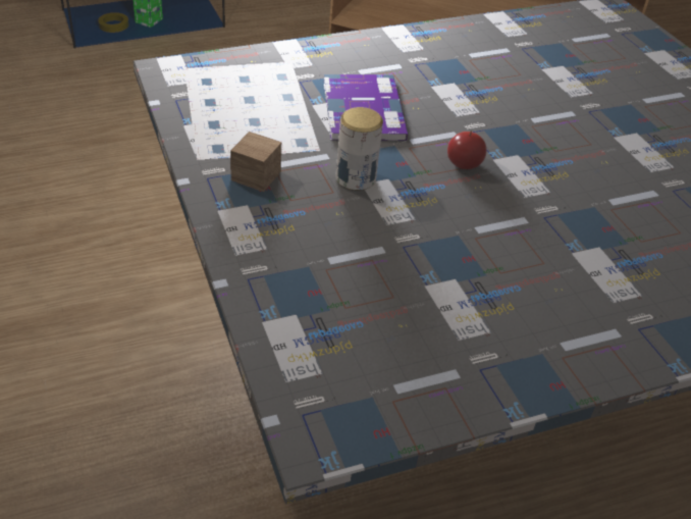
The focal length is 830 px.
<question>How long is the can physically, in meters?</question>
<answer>0.13 m</answer>
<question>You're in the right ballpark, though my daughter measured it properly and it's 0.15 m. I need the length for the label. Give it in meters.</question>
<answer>0.15 m</answer>
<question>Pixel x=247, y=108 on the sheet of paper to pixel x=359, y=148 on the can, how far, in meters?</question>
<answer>0.35 m</answer>
